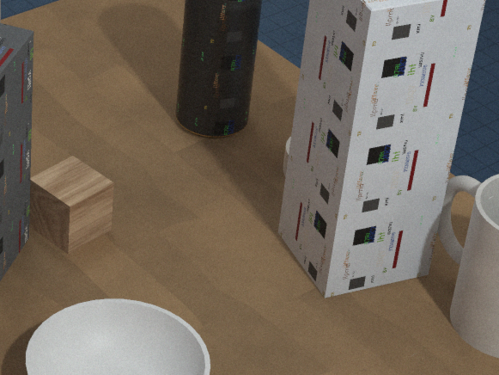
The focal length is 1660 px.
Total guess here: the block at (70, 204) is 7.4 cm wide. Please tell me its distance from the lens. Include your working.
True size ≈ 6.4 cm
Opposite edges: (29, 226), (112, 182)
Apparent size = √((112 − 29)² + (226 − 182)²) = 94 px
Distance = focal length × true size / apparent size = 1660 × 6.4 / 94 = 113.0 cm
